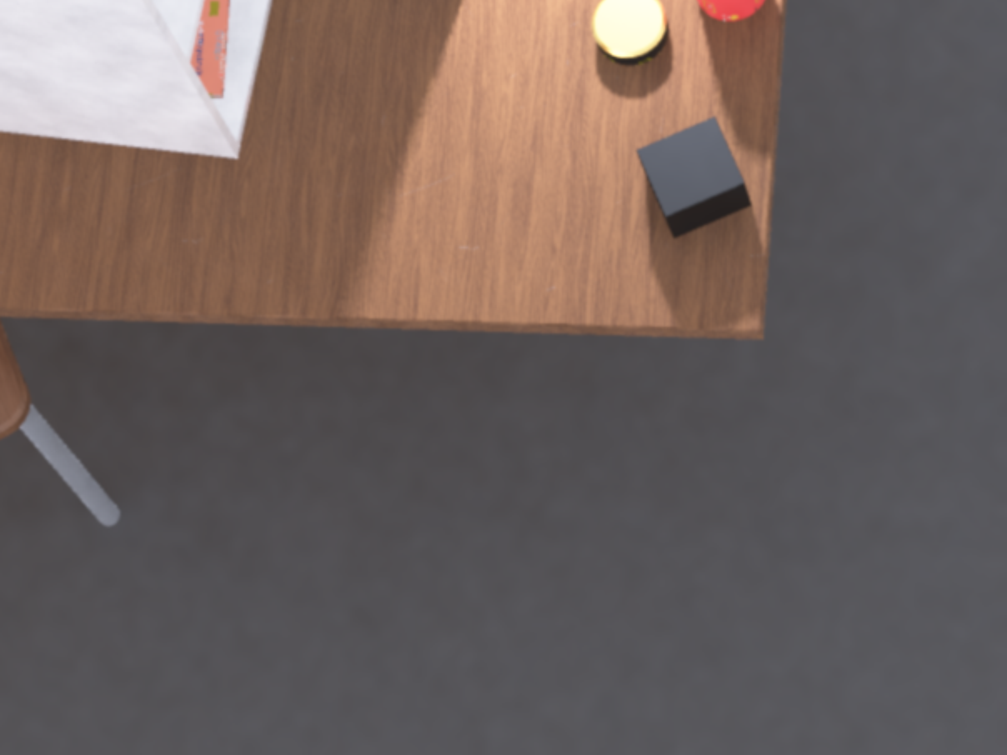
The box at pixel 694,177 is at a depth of 15.9 feet.
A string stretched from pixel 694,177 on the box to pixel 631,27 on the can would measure 0.7 feet.
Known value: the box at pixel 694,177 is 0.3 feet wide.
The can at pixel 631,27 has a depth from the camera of 15.5 feet.
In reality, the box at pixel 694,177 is 0.3 feet wide.
